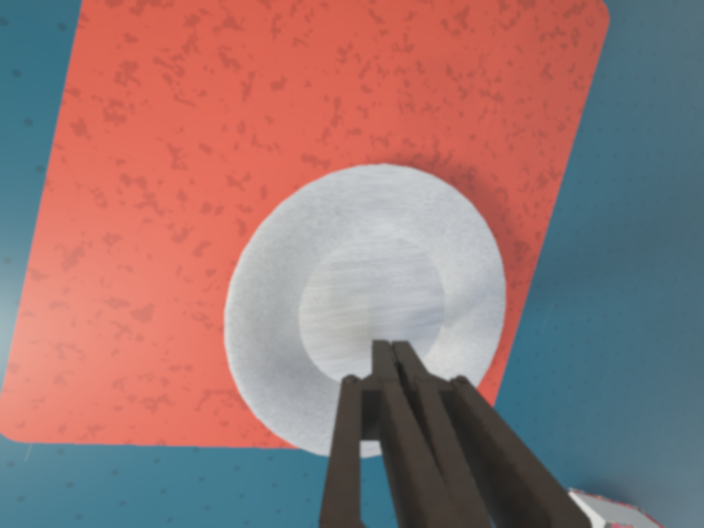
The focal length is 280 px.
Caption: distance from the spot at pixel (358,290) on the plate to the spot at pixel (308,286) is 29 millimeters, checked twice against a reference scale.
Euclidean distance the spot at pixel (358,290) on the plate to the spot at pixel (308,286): 29 millimeters
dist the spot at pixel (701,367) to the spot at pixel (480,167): 349 millimeters
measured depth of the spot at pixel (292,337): 154 millimeters
